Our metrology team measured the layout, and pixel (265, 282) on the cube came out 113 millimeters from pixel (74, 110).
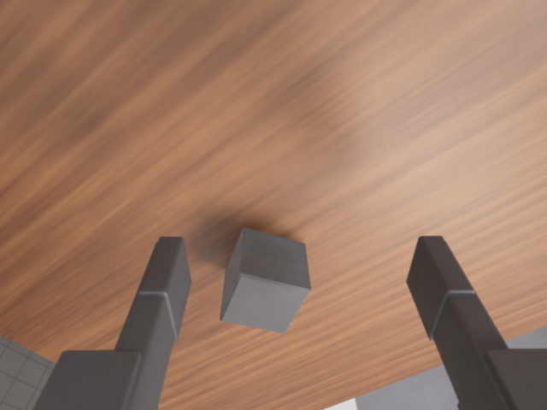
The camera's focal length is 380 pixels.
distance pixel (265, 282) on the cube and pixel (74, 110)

113 millimeters

